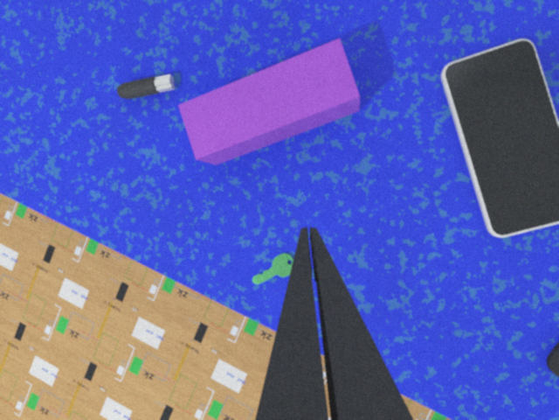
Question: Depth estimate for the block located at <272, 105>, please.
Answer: 30 centimeters

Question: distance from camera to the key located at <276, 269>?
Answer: 34.5 centimeters

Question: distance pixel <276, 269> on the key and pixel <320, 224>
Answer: 5.5 centimeters

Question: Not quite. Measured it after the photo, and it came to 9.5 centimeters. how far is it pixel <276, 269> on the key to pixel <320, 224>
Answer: 9.5 centimeters

